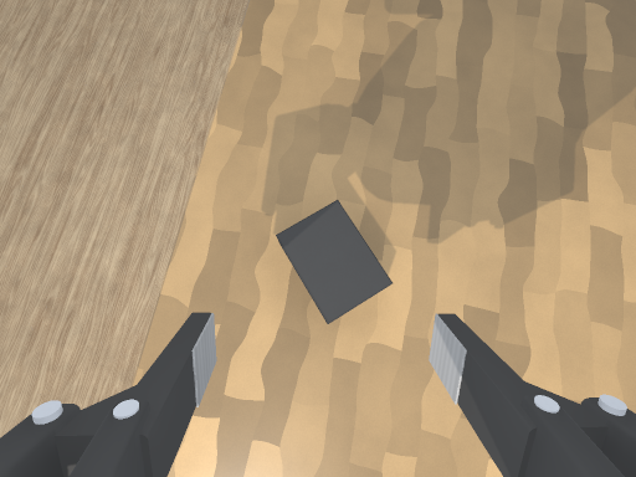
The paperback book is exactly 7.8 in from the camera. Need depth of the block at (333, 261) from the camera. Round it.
That's 7 in.
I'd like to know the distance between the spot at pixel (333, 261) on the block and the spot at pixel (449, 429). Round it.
Somewhere around 4 in.
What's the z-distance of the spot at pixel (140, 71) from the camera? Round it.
The spot at pixel (140, 71) sits about 47 in away.
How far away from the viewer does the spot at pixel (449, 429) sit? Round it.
Its depth is about 7 in.
